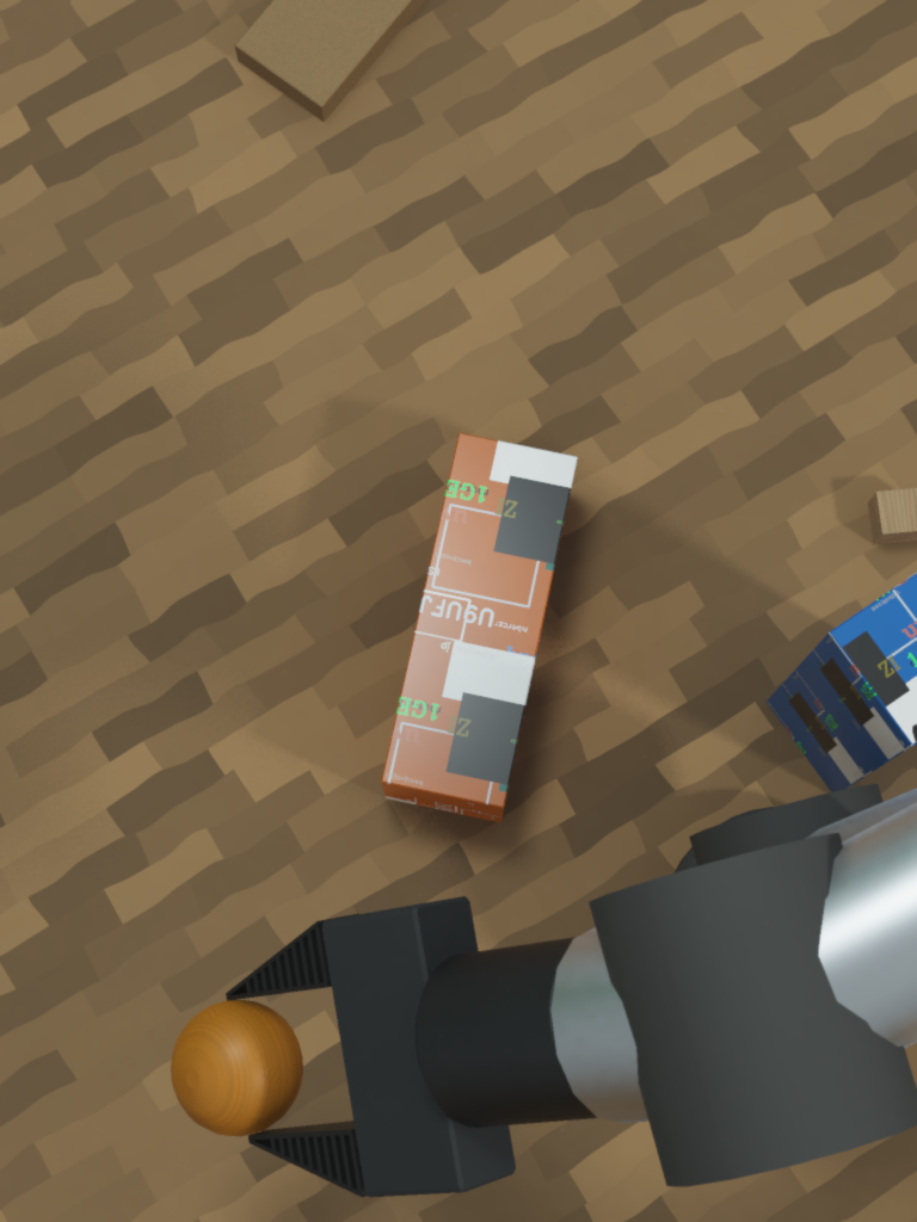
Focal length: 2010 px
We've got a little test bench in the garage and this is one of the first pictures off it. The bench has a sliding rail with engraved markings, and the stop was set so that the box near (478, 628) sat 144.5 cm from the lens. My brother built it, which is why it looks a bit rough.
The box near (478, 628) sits 144.5 cm from the camera.
